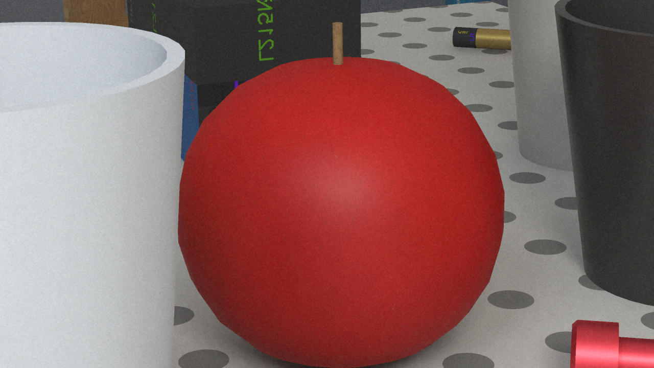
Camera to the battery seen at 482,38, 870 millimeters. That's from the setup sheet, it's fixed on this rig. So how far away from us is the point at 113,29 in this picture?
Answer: 302 millimeters
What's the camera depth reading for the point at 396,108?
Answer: 391 millimeters
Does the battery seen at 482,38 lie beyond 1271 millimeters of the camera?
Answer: no
